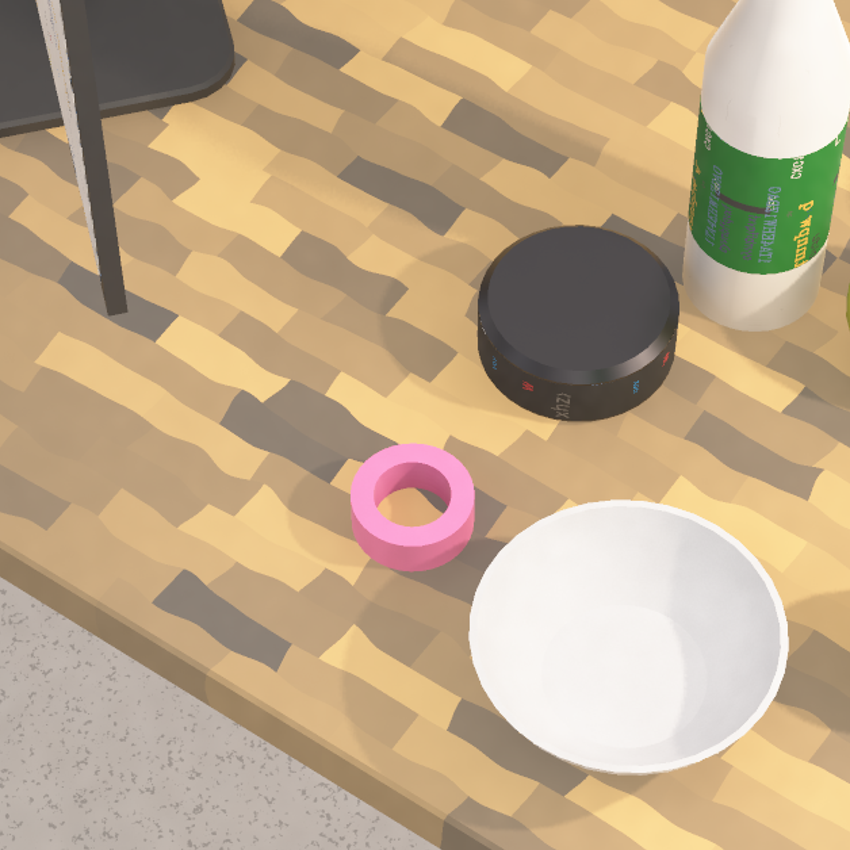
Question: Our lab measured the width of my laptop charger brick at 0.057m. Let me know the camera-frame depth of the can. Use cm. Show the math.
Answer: Actual span: about 8.3 cm
Edge pixels: (478, 323), (677, 323)
Apparent span = 677 - 478 = 199 px
Focal length: about 3020 px
Depth = focal length * actual span / apparent span = 3020 * 8.3 / 199 = 126.0 cm
